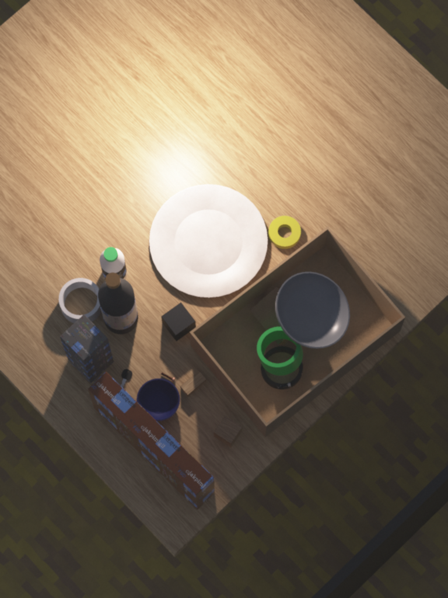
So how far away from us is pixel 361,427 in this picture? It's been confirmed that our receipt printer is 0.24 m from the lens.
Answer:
4.7 m.
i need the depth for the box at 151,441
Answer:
3.73 m.
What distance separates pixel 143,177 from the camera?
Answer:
4.08 m.
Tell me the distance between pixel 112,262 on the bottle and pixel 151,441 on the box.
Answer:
0.42 m.
